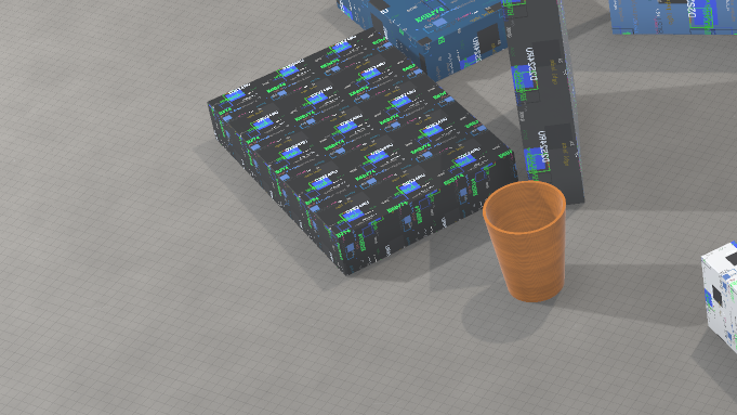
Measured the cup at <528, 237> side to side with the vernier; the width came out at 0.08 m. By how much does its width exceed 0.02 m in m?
0.06 m

